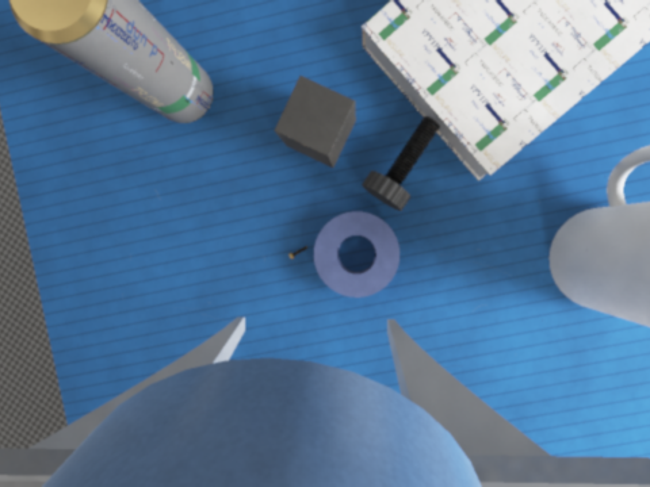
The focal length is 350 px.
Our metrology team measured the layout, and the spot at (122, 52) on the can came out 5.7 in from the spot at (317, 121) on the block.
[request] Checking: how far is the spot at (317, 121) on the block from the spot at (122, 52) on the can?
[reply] No need to estimate: it's 5.7 in.
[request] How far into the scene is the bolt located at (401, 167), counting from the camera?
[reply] The depth is 12.5 in.
